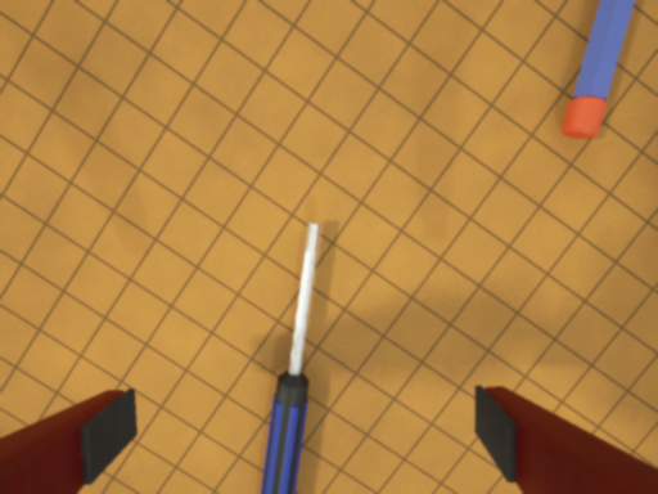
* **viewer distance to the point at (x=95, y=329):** 0.14 meters.
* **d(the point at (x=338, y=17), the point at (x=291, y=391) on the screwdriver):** 0.13 meters.
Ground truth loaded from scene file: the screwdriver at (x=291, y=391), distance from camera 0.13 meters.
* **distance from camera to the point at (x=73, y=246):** 0.14 meters.
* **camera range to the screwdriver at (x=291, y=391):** 0.13 meters.
